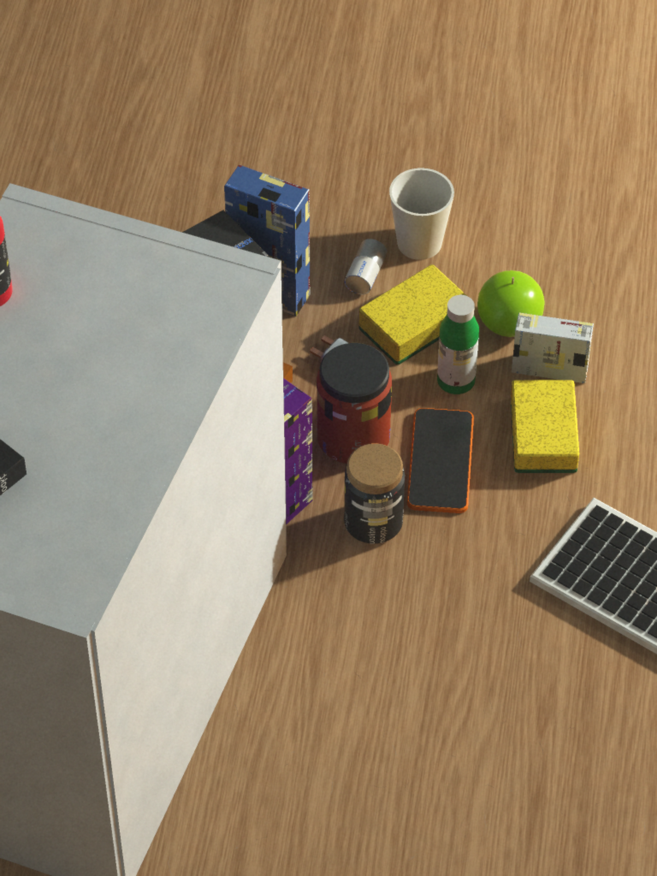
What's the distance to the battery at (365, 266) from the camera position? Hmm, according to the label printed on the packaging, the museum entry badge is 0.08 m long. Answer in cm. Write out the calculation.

Real span ≈ 6.9 cm
Endpoints: (354, 291), (377, 240)
Span in the image = √((377 − 354)² + (291 − 240)²) = 56 px
Focal length ≈ 2620 px
Depth = focal length × real span / span in the image = 2620 × 6.9 / 56 = 322.8 cm
